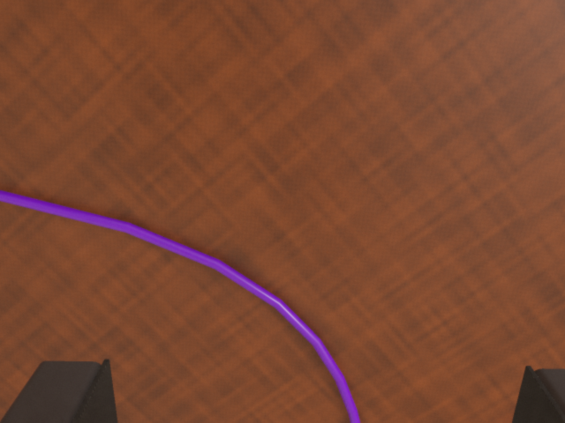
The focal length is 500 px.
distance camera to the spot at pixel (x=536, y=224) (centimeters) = 19.9
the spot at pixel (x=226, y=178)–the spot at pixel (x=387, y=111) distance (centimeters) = 6.7
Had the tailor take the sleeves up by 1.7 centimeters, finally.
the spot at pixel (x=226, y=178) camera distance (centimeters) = 19.9
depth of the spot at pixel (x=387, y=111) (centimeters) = 18.7
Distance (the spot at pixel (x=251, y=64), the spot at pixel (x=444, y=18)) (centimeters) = 7
